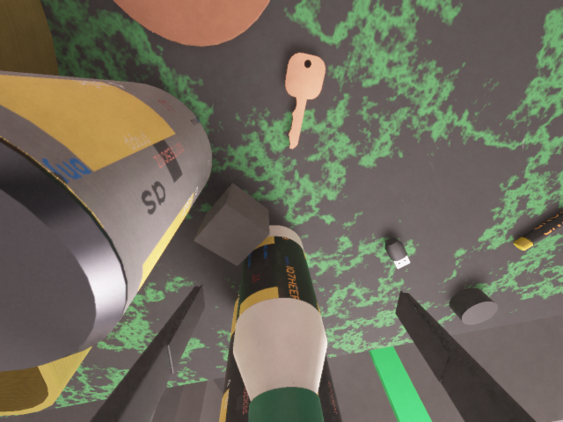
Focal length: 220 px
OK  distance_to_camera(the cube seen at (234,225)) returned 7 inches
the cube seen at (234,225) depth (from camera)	7 inches.
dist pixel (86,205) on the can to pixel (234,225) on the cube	5 inches.
